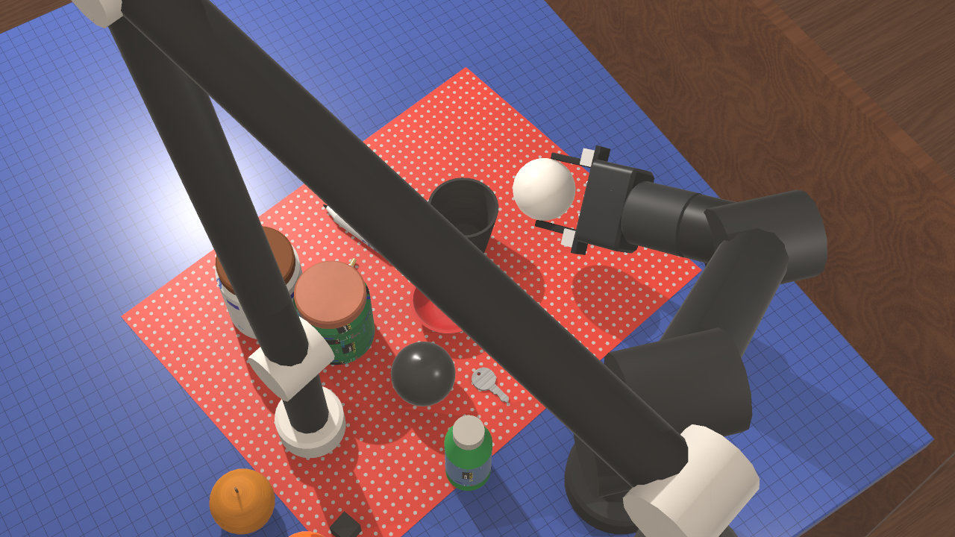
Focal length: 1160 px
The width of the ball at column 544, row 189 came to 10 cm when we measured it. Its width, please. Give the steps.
True size = 10.0 cm, as given
So the width is 10.0 cm.
